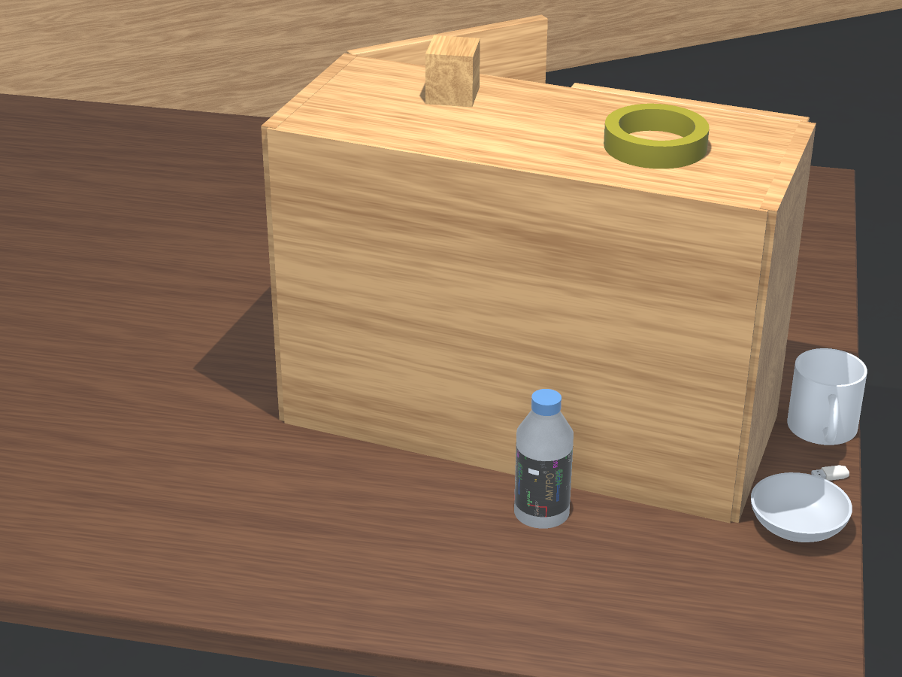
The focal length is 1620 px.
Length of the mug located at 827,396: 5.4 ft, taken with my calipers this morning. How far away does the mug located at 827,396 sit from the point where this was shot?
Around 5.9 ft.
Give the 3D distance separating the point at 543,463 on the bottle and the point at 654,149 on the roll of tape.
Around 1.1 ft.
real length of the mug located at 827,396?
5.4 ft can't be right. It looks like about 0.4 ft.
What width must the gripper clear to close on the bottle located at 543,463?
Around 0.2 ft.
